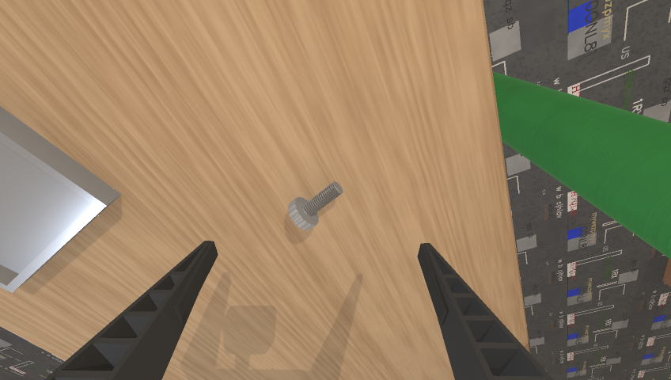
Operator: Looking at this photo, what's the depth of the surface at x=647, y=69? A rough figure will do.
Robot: 72 cm
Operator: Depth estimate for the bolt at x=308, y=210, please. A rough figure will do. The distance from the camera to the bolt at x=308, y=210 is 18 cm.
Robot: 18 cm
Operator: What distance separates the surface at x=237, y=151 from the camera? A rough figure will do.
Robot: 18 cm
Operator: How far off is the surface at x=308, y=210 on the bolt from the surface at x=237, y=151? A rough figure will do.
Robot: 6 cm
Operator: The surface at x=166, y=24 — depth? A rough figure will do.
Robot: 14 cm
